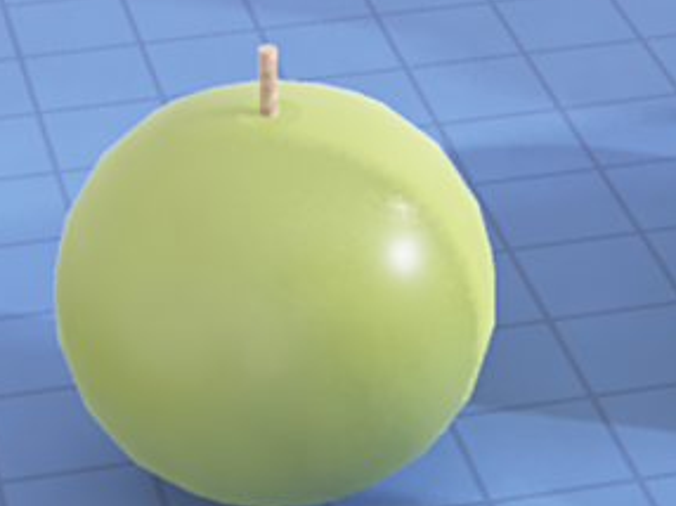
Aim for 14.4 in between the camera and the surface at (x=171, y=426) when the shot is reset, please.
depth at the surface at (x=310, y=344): 15.9 in
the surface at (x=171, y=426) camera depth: 16.2 in
